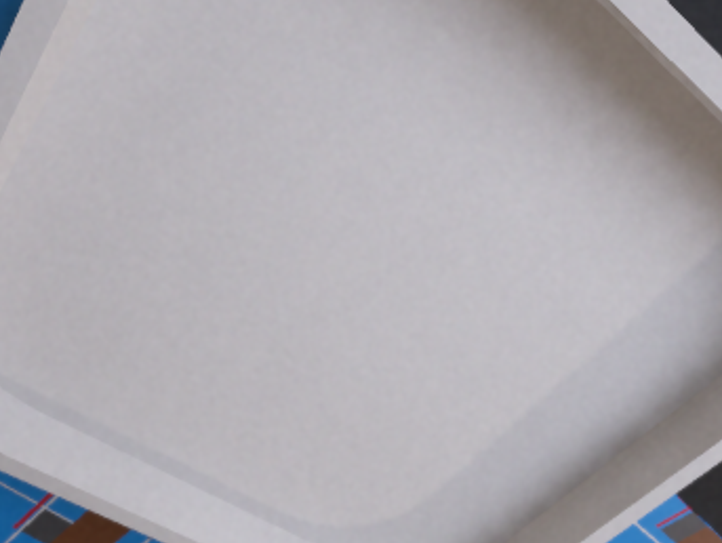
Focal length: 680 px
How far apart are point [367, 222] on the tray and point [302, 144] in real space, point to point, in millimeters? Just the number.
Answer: 27
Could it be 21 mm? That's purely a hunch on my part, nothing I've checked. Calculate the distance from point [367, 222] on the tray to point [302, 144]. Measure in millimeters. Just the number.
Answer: 27
